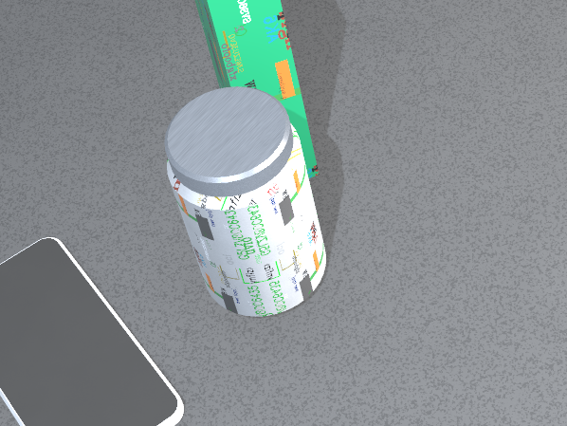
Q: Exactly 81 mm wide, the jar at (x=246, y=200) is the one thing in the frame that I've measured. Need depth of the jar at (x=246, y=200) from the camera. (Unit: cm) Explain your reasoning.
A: Real span = 8.1 cm (as stated)
Endpoints: (184, 222), (308, 180)
Span in pixels = sqrt((308 - 184)^2 + (222 - 180)^2) = 131 px
Focal length ≈ 1400 px
Depth = focal length * real span / span in pixels = 1400 * 8.1 / 131 = 86.6 cm
